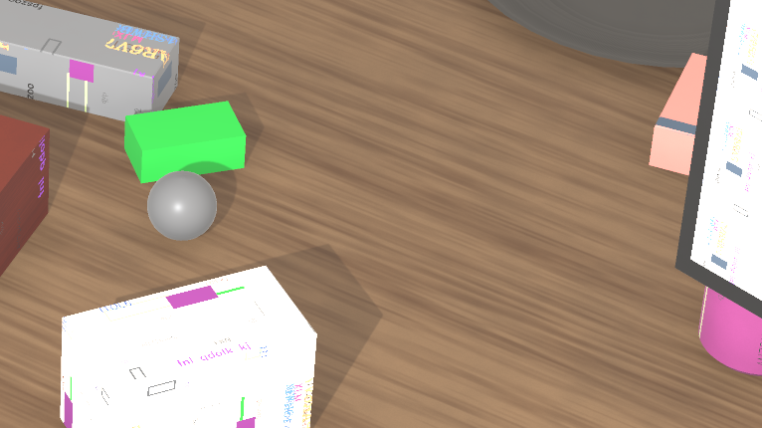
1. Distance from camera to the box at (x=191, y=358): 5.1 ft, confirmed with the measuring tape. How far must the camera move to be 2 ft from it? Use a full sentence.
It works out to 3.1 ft.
